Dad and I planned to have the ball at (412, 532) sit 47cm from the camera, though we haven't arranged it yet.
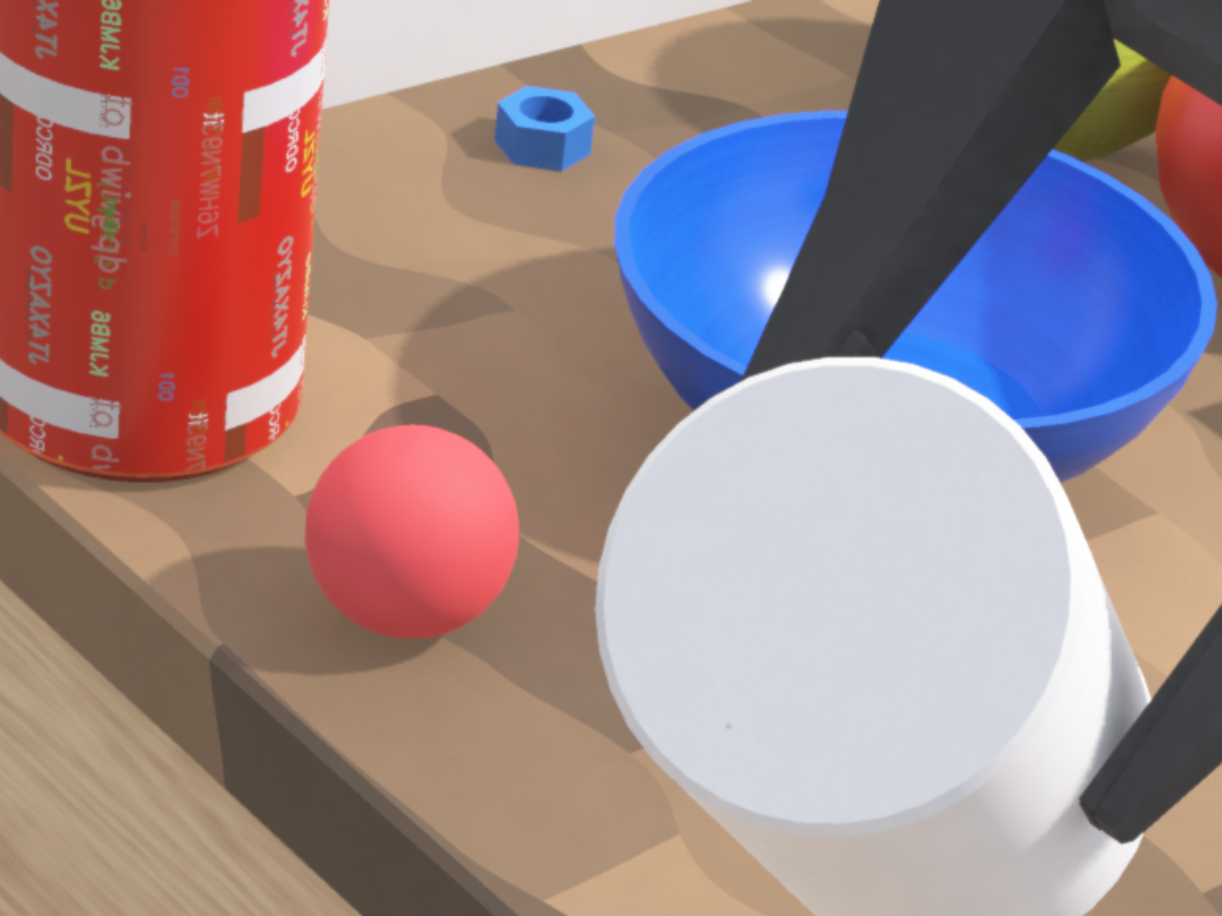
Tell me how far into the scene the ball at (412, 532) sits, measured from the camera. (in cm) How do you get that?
Physical size ≈ 3.9 cm
Endpoints: (305, 532), (517, 532)
Size in pixels = 517 - 305 = 212 px
Focal length ≈ 3910 px
Distance = focal length * physical size / size in pixels = 3910 * 3.9 / 212 = 71.9 cm
